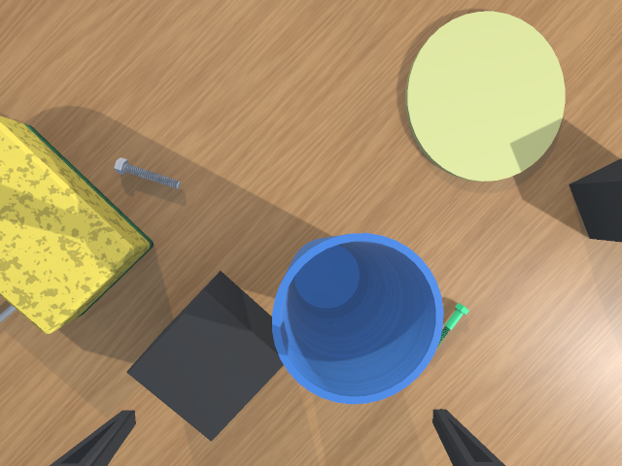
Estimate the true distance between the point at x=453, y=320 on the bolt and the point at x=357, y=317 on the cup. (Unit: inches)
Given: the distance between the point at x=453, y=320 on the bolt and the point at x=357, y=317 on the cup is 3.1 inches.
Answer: 3.1 inches
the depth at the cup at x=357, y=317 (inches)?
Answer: 8.9 inches
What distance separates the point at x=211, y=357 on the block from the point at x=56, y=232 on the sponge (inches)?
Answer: 4.2 inches
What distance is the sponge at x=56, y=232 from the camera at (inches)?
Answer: 7.9 inches
